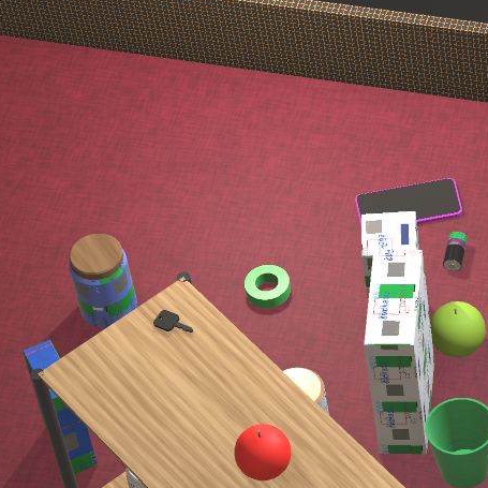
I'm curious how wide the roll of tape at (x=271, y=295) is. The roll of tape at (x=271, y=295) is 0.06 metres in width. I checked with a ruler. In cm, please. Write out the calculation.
Real size ≈ 6.0 cm (given)
So the width is 6.0 cm.
